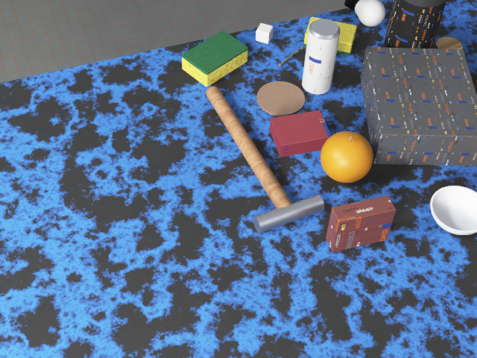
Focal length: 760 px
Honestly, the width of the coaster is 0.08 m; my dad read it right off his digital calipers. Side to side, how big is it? 0.08 m.
